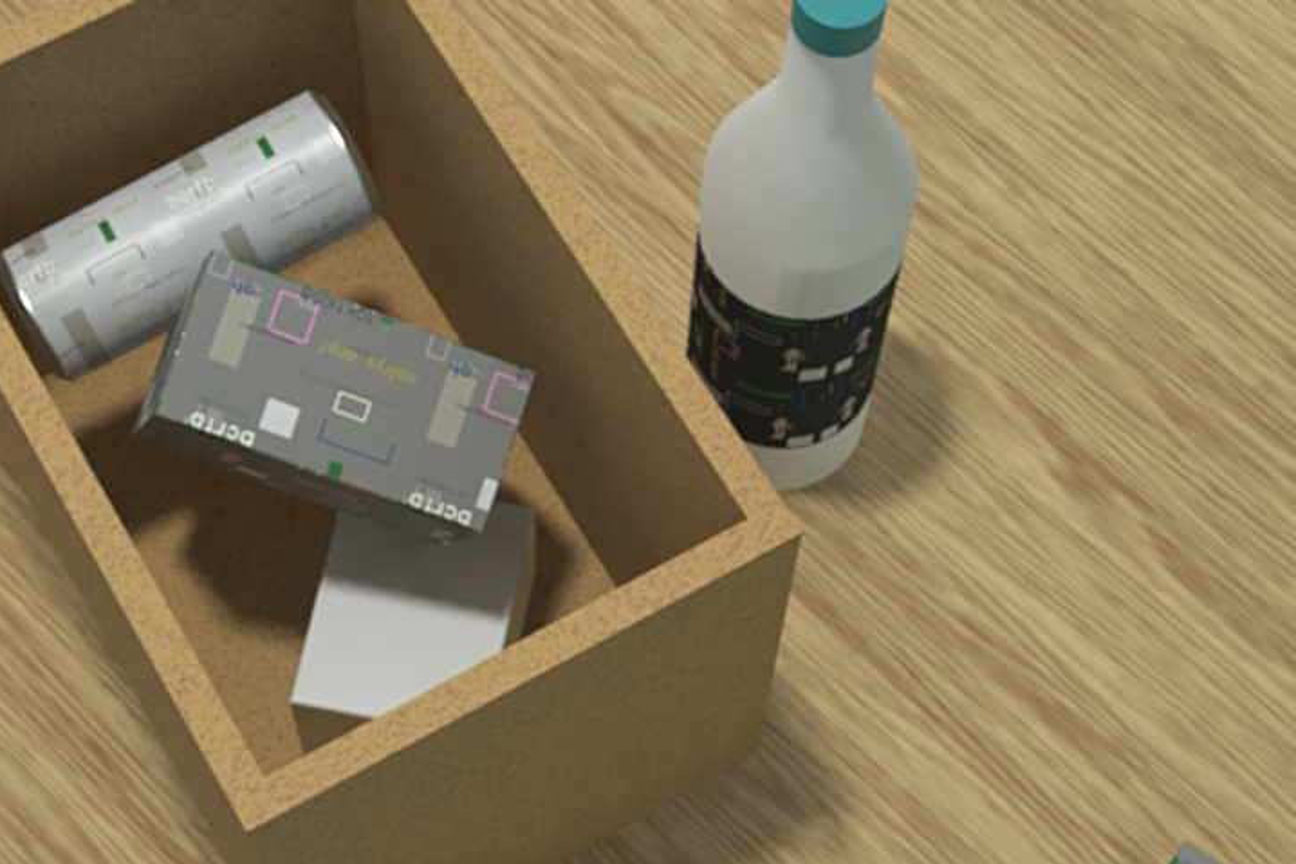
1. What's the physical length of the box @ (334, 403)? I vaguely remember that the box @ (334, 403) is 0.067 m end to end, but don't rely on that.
Approximately 0.126 m.
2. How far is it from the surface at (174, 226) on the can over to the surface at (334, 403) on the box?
Approximately 0.088 m.
